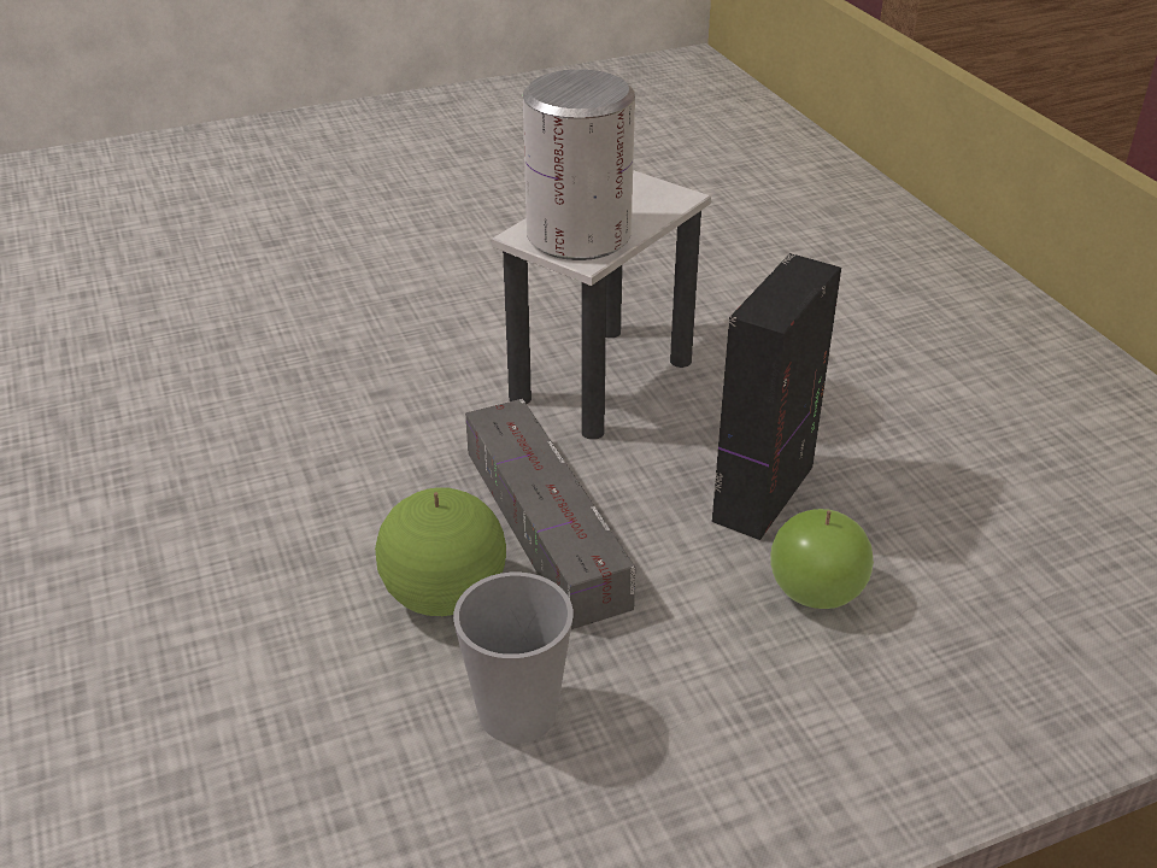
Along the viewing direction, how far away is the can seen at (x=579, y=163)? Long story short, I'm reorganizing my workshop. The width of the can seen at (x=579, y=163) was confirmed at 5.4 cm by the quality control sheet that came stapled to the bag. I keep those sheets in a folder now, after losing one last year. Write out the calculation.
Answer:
Actual size = 5.4 cm (given)
Endpoints: (524, 164), (632, 164)
Size in pixels = 632 - 524 = 108 px
Focal length ≈ 1270 px
Distance = focal length × actual size / size in pixels = 1270 × 5.4 / 108 = 63.5 cm
